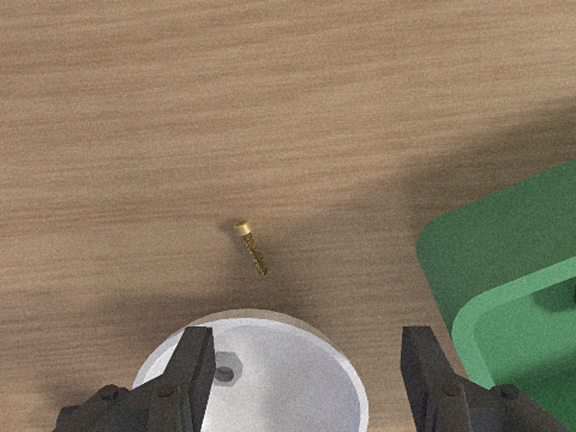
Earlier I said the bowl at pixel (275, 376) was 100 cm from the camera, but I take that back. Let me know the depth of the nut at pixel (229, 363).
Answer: 21.4 cm
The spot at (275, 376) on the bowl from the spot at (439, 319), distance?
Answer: 7.4 cm
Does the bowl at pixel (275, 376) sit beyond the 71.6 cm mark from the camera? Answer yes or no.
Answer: no
